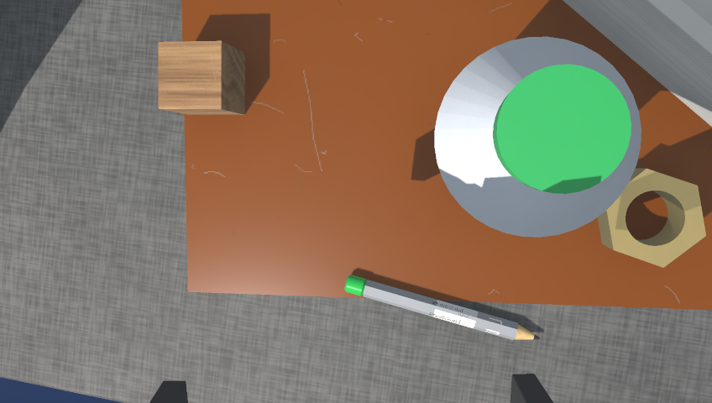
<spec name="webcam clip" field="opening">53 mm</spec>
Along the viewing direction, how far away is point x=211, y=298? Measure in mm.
314 millimetres
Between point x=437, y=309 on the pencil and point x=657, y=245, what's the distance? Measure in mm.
103 millimetres
